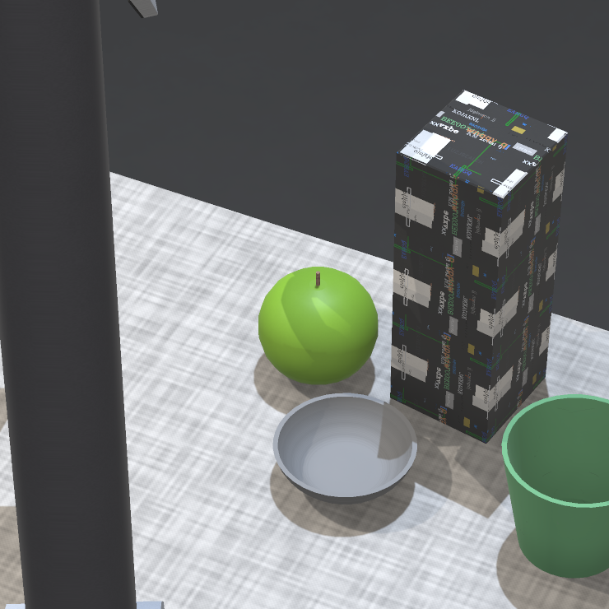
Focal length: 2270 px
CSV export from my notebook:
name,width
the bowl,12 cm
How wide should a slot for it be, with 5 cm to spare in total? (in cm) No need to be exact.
17

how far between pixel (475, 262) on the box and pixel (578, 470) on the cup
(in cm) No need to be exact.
20

